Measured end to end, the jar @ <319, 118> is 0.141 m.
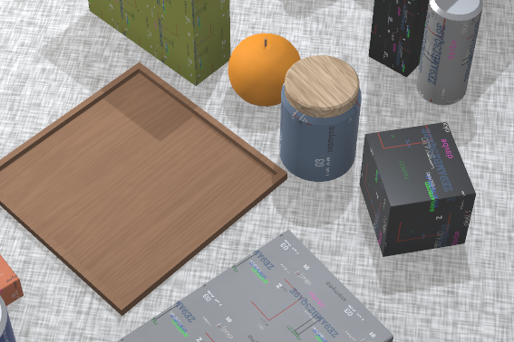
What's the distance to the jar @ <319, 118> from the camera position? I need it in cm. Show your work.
Physical size = 14.1 cm, as given
Edges: (317, 181), (322, 55)
Apparent size = √((322 - 317)² + (181 - 55)²) = 126 px
Focal length ≈ 1200 px
Depth = focal length · physical size / apparent size = 1200 · 14.1 / 126 = 134.3 cm
